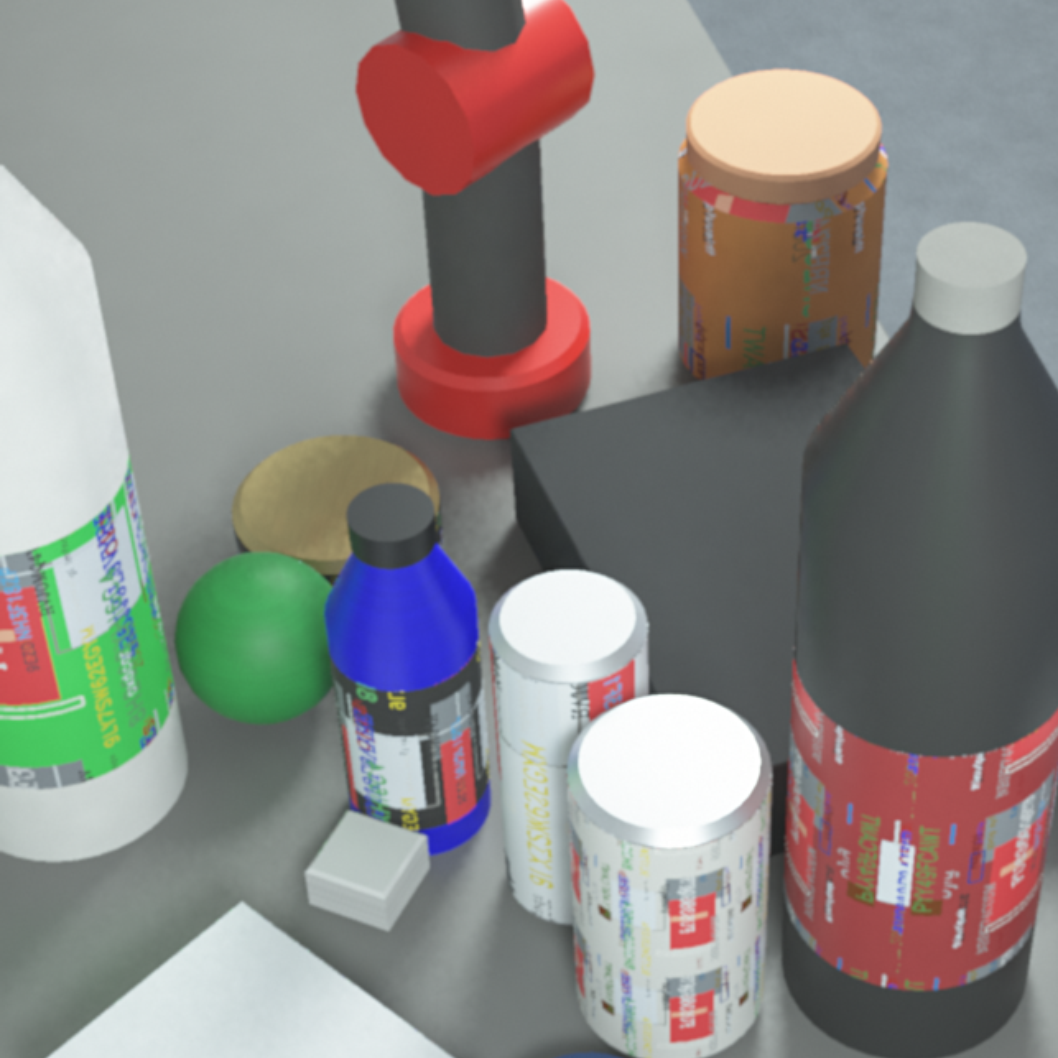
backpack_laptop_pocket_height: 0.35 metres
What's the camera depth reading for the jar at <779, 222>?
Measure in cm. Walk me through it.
Real size: about 12.3 cm
Edges: (782, 71), (782, 357)
Apparent size = 357 - 71 = 286 px
Focal length: about 2600 px
Depth = focal length * real size / apparent size = 2600 * 12.3 / 286 = 111.8 cm
